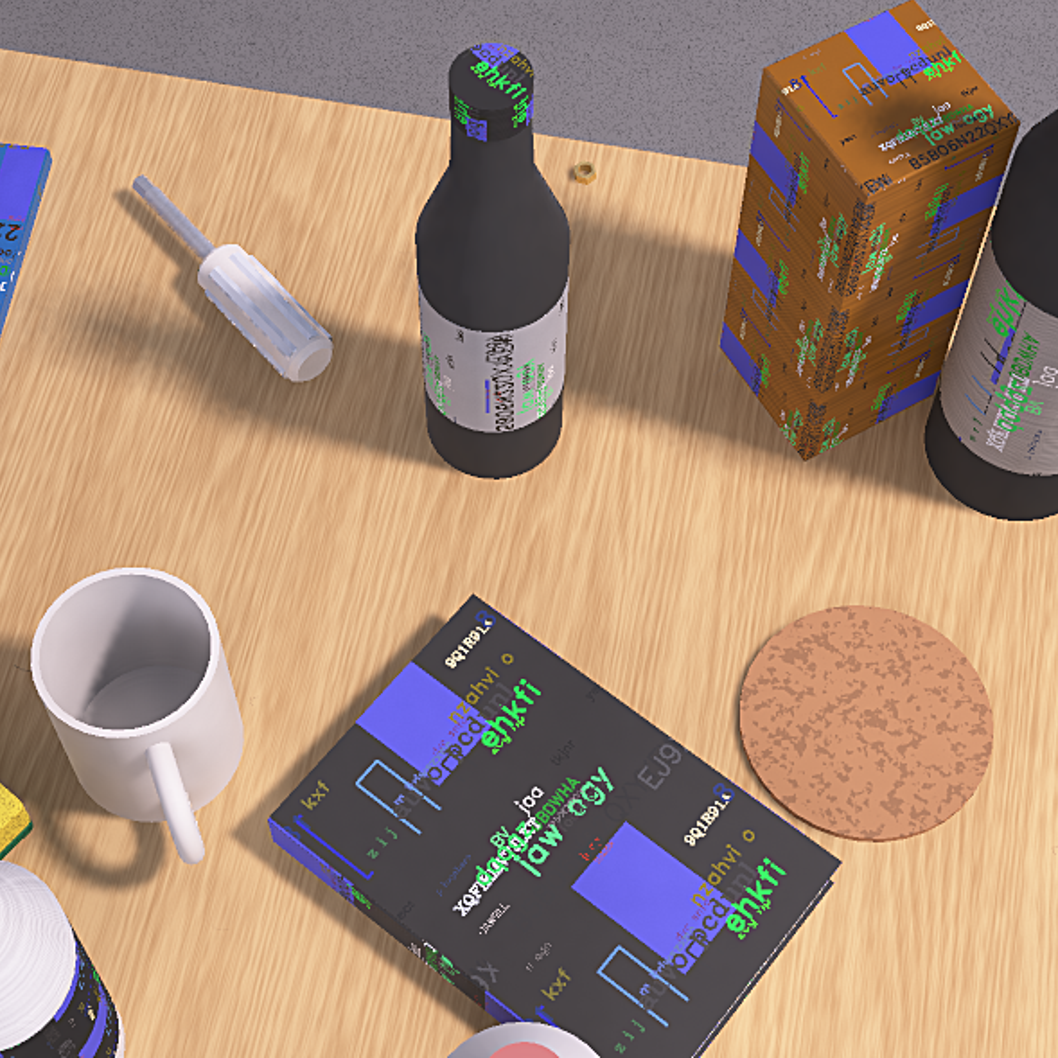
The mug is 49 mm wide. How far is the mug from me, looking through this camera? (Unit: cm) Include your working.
True size ~ 4.9 cm, as given
Endpoints: (67, 753), (230, 681)
Size in pixels = sqrt((230 - 67)**2 + (753 - 681)**2) = 178 px
Focal length ~ 2180 px
Depth = focal length * true size / size in pixels = 2180 * 4.9 / 178 = 60.0 cm
